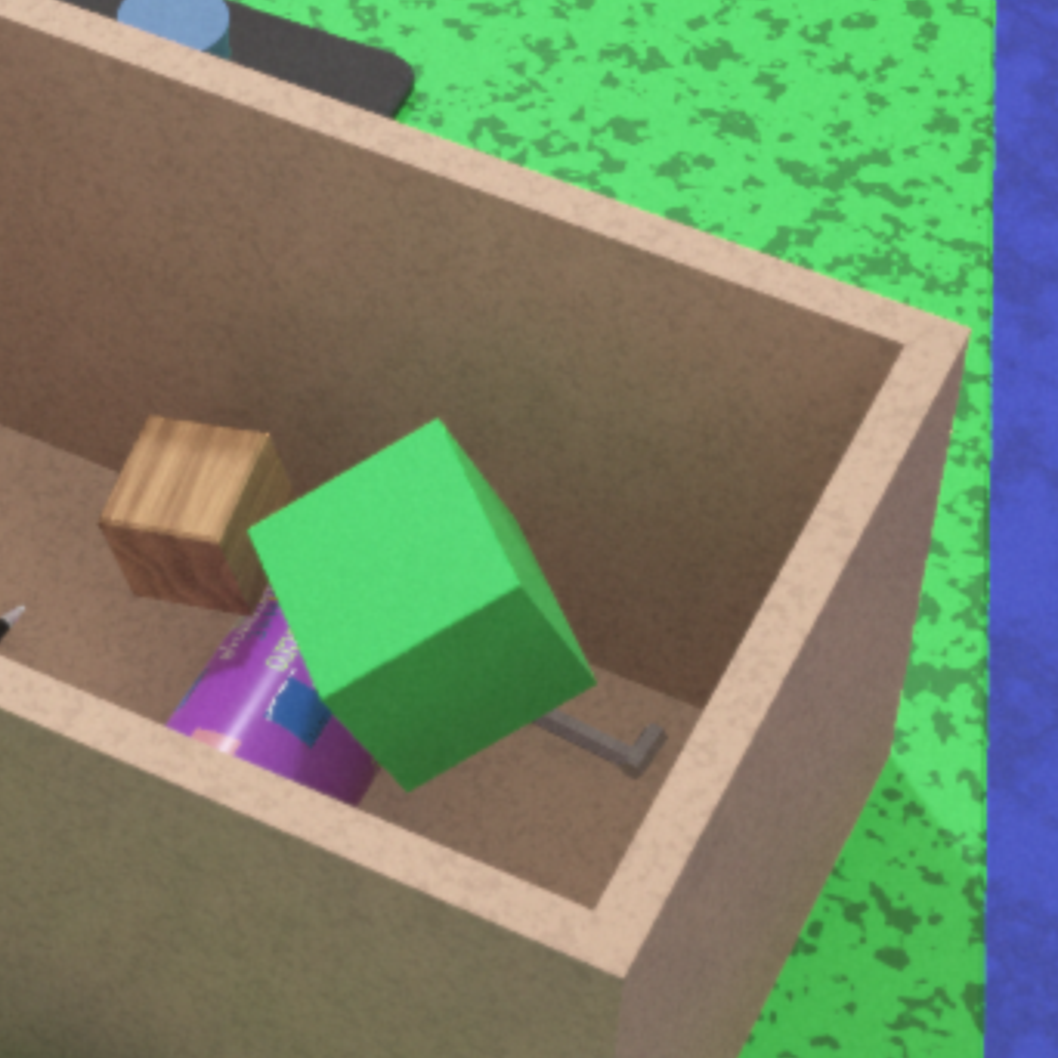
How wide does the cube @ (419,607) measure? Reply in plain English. About 61 millimeters.
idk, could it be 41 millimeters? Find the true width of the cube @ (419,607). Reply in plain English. My estimate is 61 millimeters.
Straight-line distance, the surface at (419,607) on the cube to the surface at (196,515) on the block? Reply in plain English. Estimated: 87 millimeters.
